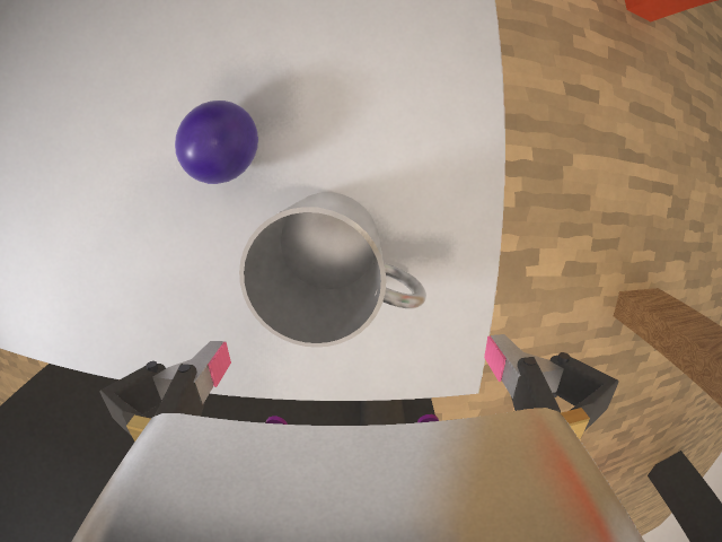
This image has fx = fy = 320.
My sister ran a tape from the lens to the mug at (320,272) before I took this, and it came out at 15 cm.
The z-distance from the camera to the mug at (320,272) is 15 cm.
